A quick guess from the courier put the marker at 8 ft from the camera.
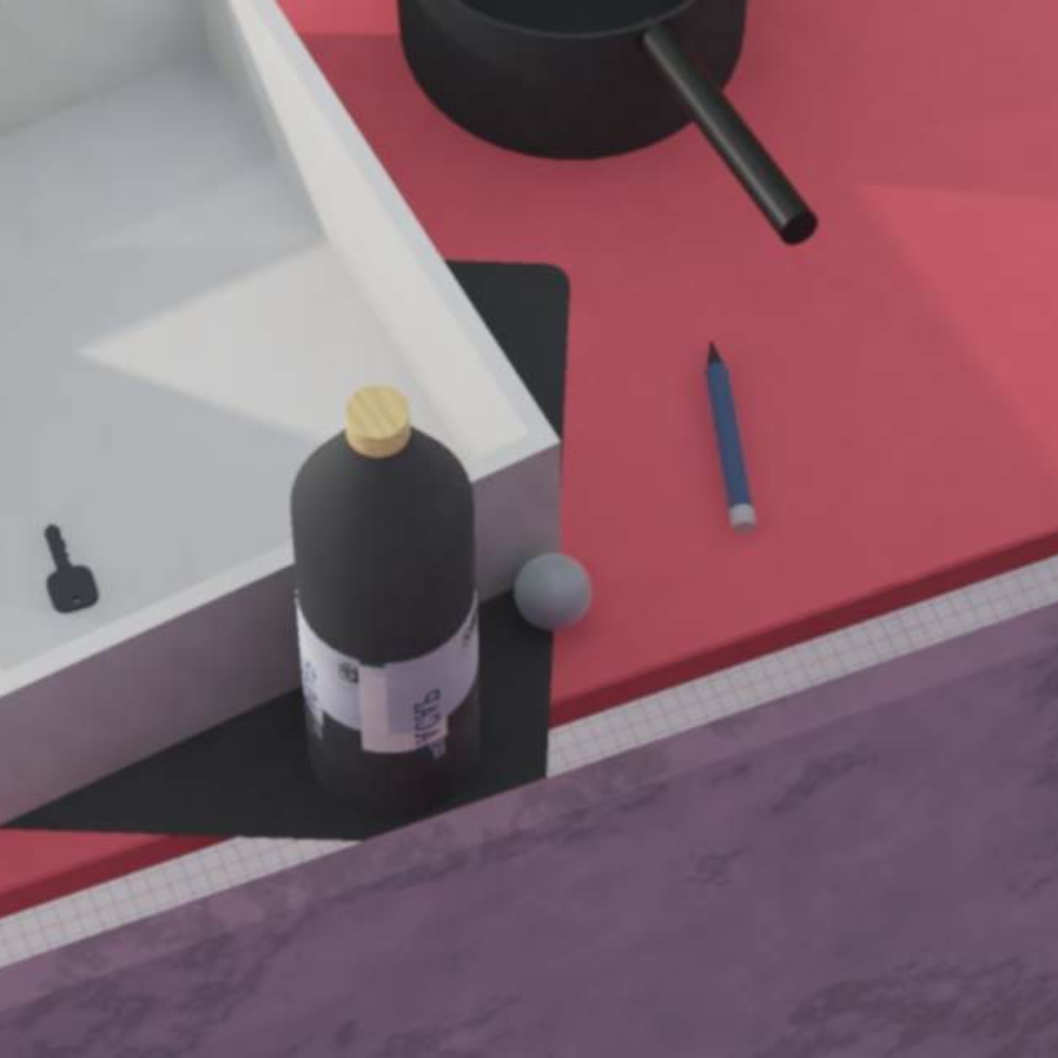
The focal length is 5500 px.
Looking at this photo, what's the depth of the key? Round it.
9 ft

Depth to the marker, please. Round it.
10 ft

